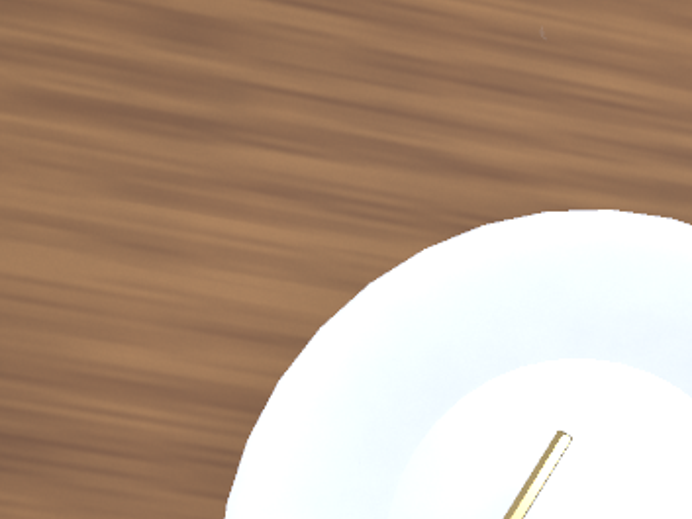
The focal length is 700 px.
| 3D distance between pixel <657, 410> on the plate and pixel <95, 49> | 7 inches |
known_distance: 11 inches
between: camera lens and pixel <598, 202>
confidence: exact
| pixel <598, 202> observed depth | 11 inches |
